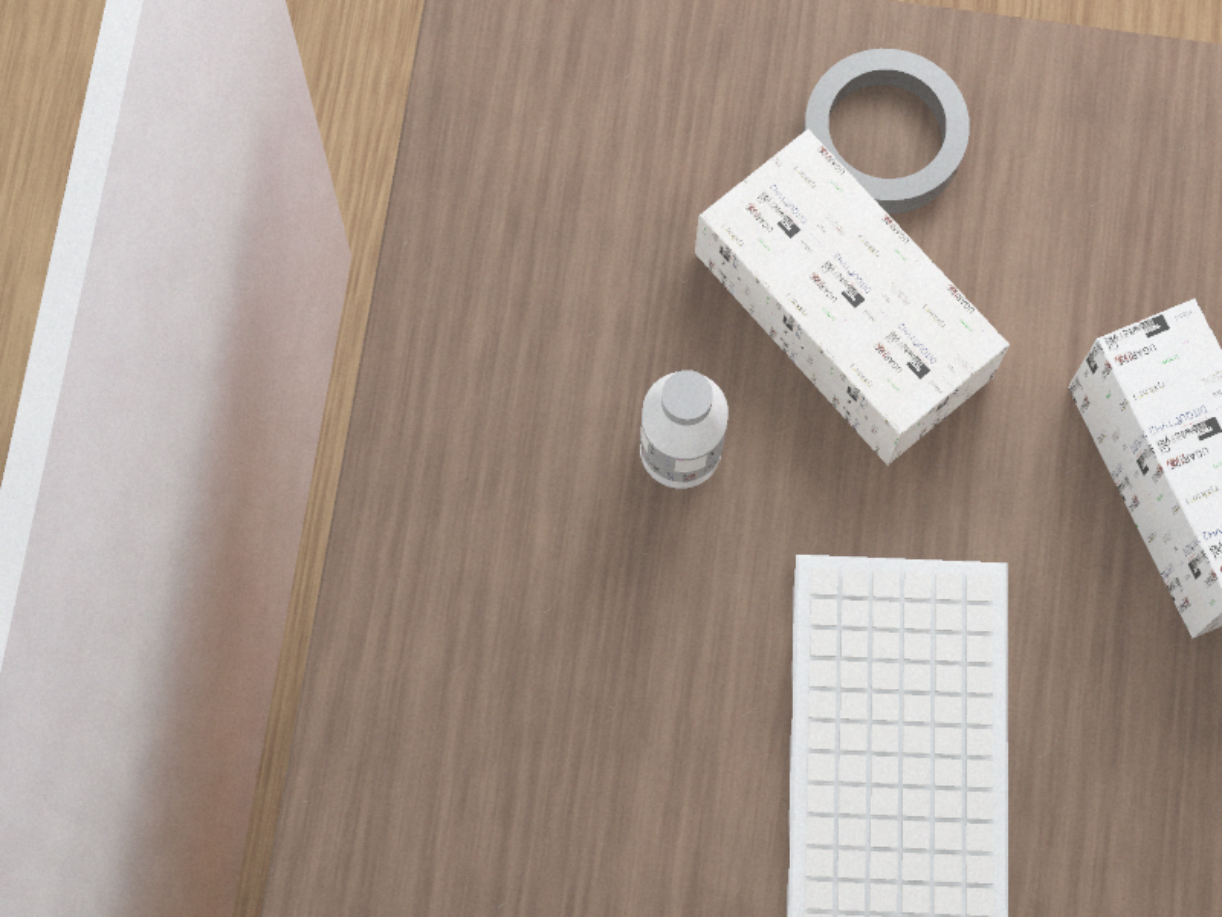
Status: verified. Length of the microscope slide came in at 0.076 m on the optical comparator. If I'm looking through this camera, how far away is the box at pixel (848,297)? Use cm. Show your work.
Real span: about 19.0 cm
Edge pixels: (744, 180), (952, 409)
Span in the image = sqrt((952 - 744)^2 + (409 - 180)^2) = 309 px
Focal length: about 2540 px
Depth = focal length * real span / span in the image = 2540 * 19.0 / 309 = 156.2 cm
